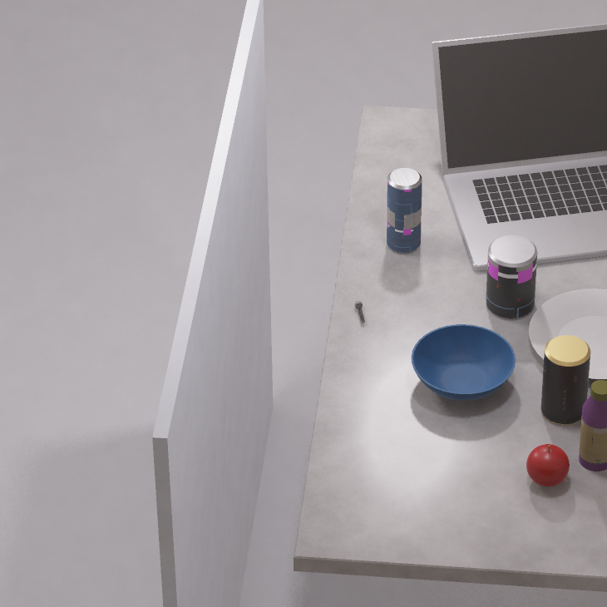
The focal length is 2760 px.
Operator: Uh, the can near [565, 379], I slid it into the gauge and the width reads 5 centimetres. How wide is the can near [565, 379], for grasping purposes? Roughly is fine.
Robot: 5 centimetres
